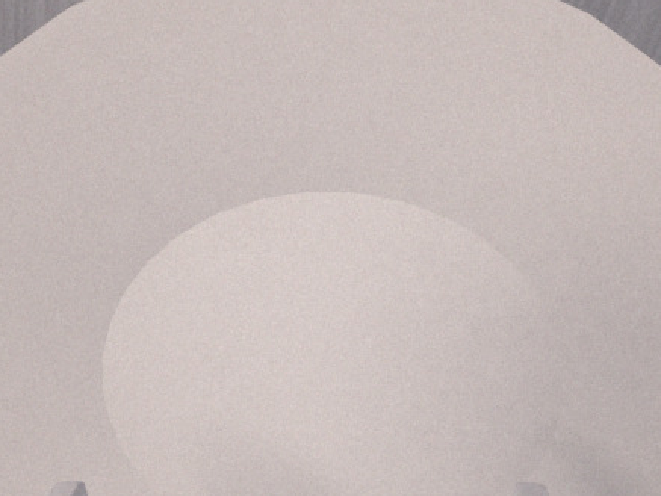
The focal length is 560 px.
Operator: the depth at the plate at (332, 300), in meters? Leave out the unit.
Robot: 0.122
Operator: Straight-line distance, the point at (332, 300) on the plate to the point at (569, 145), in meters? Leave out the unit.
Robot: 0.056
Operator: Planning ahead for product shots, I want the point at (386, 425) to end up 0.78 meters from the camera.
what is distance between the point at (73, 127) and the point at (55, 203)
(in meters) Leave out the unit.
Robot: 0.016
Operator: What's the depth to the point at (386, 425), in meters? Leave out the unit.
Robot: 0.136
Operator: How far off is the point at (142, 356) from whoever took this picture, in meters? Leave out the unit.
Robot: 0.131
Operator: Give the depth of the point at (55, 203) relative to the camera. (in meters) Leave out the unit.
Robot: 0.109
